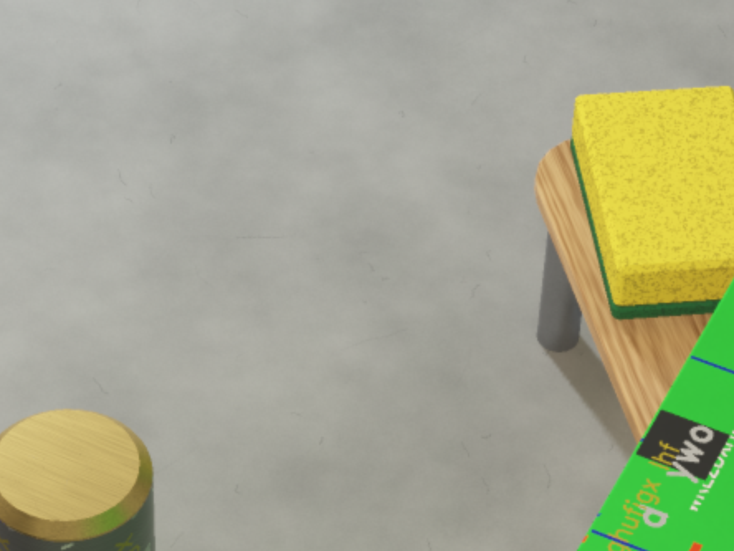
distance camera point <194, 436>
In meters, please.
About 1.162m
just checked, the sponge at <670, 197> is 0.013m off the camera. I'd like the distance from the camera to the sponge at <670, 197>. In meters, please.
About 1.096m, going by the photo. Is 0.013m a typo?
